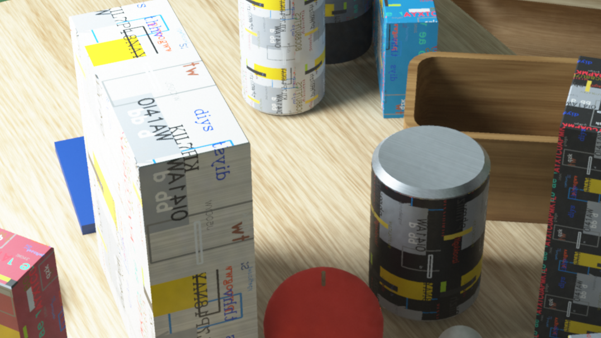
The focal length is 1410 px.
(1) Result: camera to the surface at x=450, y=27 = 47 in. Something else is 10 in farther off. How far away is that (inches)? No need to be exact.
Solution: 57
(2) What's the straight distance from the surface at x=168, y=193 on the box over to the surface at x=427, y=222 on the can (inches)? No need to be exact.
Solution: 7
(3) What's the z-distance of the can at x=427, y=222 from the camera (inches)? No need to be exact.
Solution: 34
